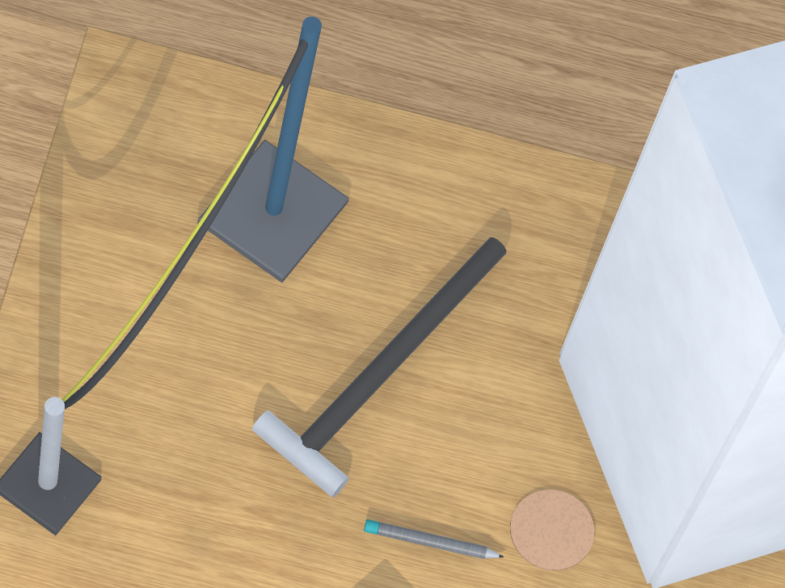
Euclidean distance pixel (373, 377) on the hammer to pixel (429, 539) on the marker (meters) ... 0.2
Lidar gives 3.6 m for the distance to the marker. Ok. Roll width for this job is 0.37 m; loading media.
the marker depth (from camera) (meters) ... 3.6
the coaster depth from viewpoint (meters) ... 3.6
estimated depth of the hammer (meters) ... 3.7
